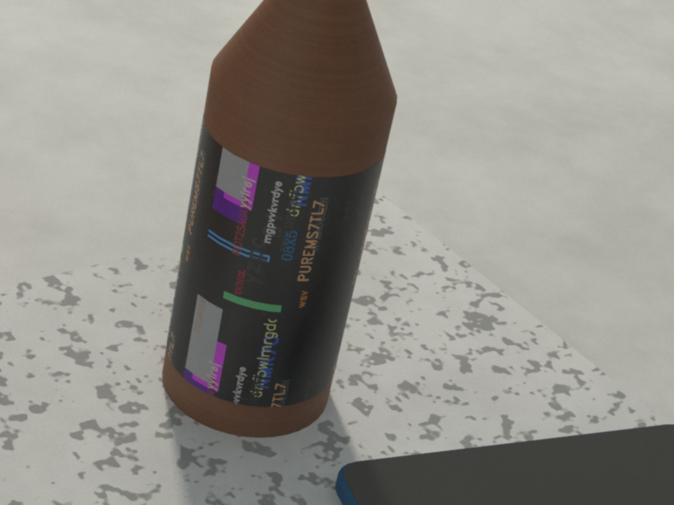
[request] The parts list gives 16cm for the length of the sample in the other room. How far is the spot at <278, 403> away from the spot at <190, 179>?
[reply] 19cm.
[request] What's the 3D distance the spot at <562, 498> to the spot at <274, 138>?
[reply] 18cm.
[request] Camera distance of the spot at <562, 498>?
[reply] 59cm.
